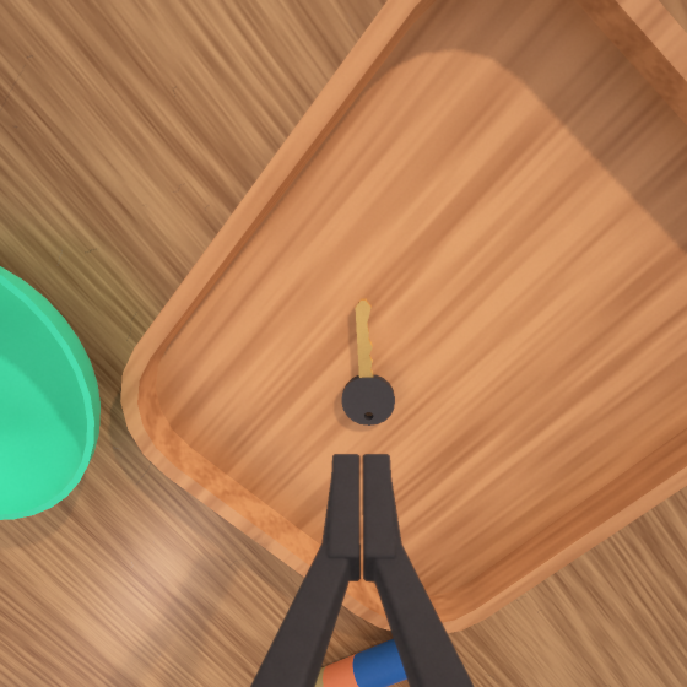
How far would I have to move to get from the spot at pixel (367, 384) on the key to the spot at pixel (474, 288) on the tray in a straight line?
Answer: Measured point to point, the spot at pixel (367, 384) on the key and the spot at pixel (474, 288) on the tray are 58 millimeters apart.
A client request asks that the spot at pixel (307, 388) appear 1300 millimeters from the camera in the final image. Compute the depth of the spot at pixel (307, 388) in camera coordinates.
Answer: The depth at the spot at pixel (307, 388) is 196 millimeters.
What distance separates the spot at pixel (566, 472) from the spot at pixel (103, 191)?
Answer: Taking depth into account, the spot at pixel (566, 472) and the spot at pixel (103, 191) are 230 millimeters apart.
